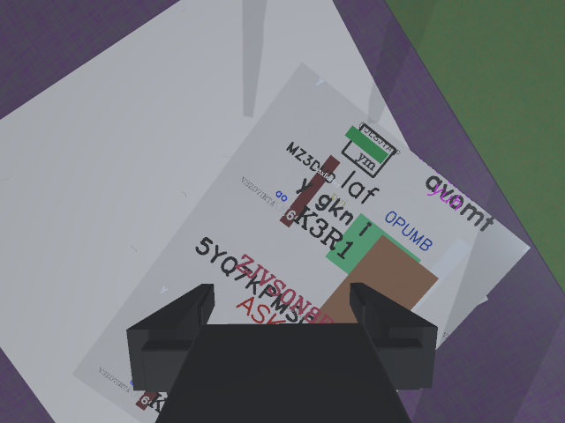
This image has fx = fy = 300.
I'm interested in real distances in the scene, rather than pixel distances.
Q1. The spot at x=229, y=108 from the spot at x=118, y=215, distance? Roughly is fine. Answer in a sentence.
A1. The distance is about 11 centimetres.

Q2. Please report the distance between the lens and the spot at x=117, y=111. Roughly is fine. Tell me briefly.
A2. Maybe 21 centimetres.

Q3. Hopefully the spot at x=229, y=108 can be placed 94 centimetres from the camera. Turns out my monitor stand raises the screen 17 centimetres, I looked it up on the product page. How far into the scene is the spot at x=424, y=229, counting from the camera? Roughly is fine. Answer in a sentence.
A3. The camera is 22 centimetres from the spot at x=424, y=229.

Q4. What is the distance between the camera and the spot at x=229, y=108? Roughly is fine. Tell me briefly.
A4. Approximately 21 centimetres.

